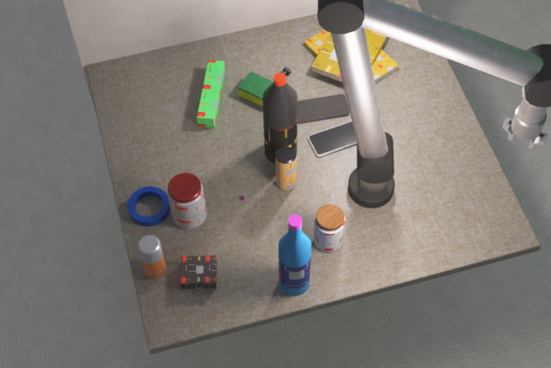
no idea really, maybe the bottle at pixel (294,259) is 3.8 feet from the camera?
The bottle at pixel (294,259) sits 6.8 feet from the camera.
